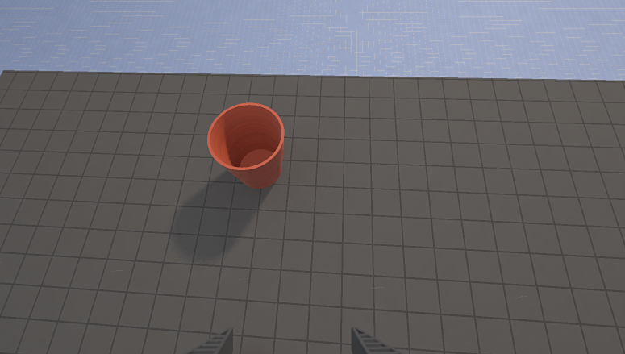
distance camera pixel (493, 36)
53.6 inches

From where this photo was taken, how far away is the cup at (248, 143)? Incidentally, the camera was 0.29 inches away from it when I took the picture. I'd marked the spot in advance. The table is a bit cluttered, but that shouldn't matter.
That 0.29 inches doesn't fit this picture. I'd estimate 15.8 inches.

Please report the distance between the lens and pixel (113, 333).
13.2 inches

